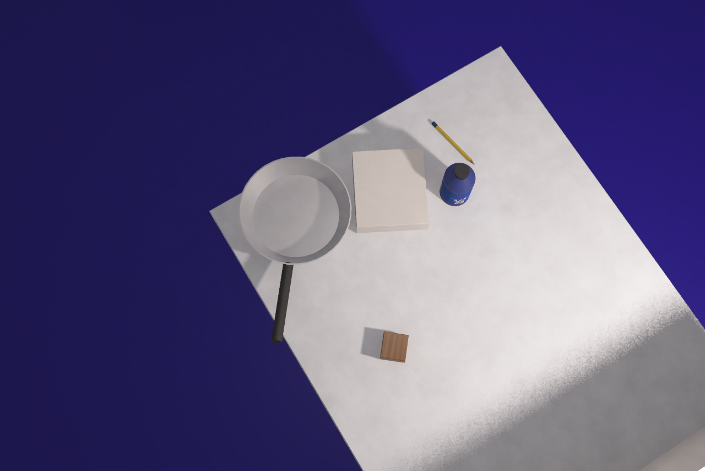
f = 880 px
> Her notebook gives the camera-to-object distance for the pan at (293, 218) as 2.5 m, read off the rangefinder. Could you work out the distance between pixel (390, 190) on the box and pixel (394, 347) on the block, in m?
0.43 m
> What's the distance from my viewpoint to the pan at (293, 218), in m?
2.5 m
